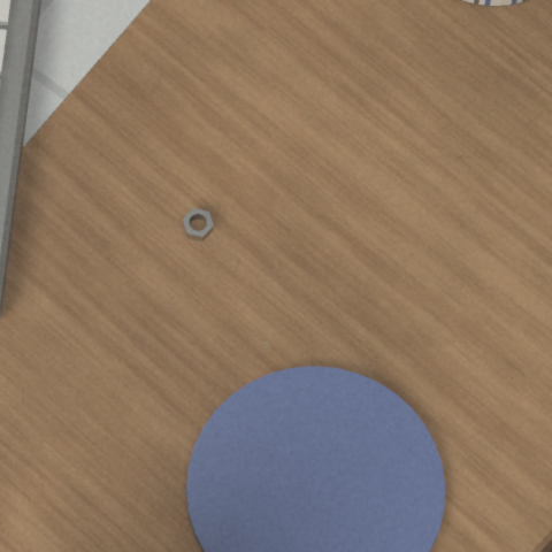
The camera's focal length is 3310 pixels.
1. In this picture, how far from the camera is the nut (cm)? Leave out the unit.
114.6
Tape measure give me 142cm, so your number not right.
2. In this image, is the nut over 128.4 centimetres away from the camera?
Yes.
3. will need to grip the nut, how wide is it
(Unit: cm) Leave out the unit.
1.3
